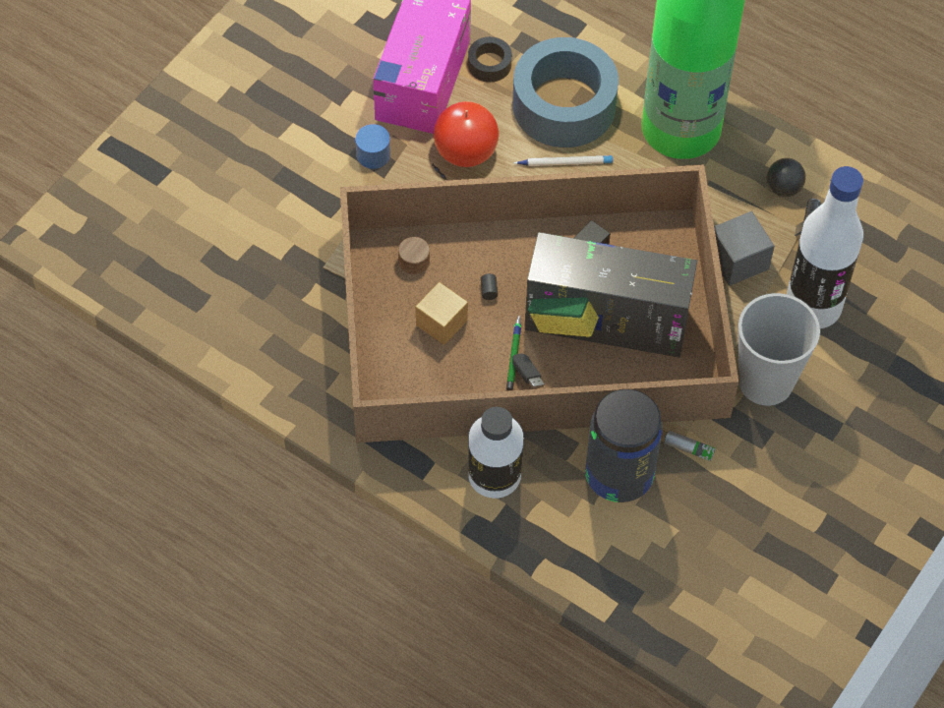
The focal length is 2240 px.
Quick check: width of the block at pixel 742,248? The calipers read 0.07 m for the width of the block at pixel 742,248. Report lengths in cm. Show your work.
Physical size ≈ 7.0 cm (given)
There's nothing to calculate: the width is 7.0 cm.
